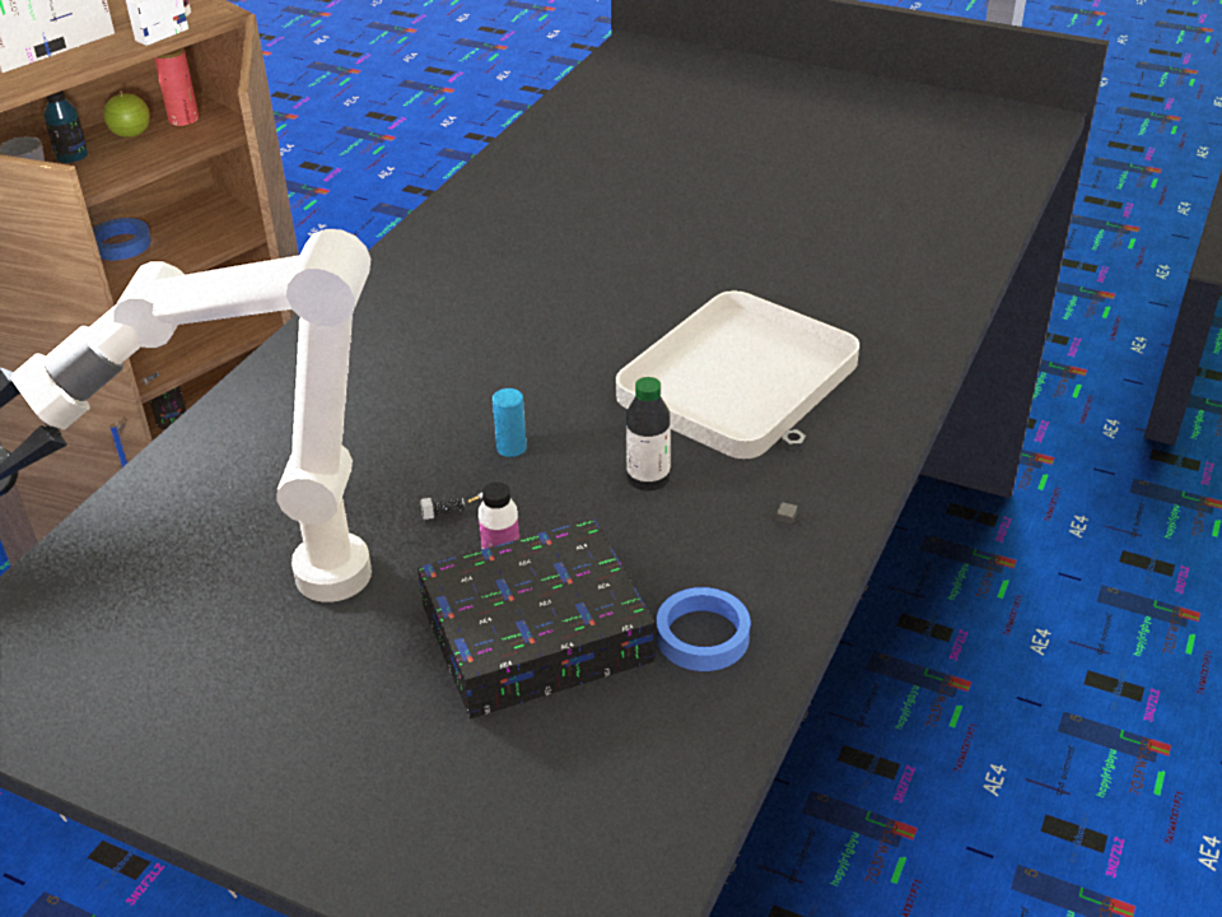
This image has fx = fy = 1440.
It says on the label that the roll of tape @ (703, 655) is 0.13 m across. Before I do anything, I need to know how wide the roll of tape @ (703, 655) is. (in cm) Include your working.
Real span = 13.0 cm (given)
There's nothing to calculate: the width is 13.0 cm.
